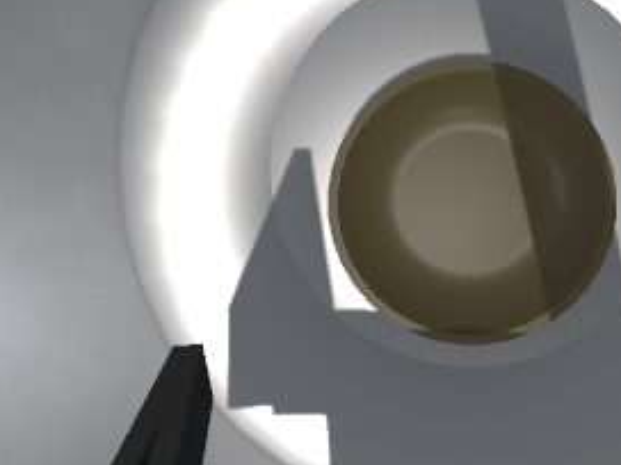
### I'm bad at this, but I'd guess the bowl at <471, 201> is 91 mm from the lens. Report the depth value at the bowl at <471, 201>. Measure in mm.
It's roughly 222 mm from the lens.

